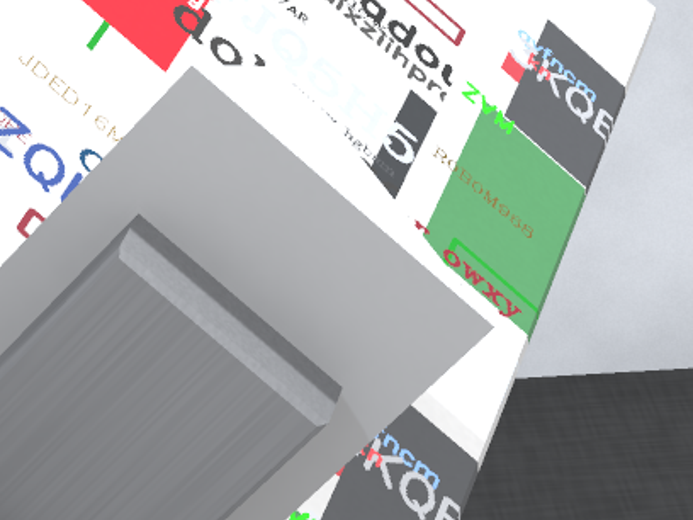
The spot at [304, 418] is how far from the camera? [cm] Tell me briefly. 21.2 centimetres from the camera.
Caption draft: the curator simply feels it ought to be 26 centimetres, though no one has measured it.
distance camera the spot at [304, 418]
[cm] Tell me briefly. Its depth is about 21.2 centimetres.
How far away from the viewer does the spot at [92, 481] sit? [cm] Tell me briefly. That's 21.8 centimetres.
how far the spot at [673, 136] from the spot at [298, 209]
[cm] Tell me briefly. 65.3 centimetres or so.
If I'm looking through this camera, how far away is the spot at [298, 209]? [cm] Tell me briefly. 21.2 centimetres or so.
